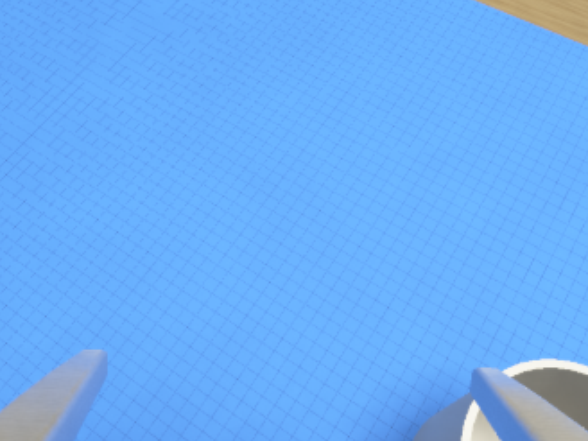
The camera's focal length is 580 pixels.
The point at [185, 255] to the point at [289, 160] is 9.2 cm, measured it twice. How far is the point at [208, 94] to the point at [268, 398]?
20.9 cm
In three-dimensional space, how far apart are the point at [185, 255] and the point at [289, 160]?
9.2 cm
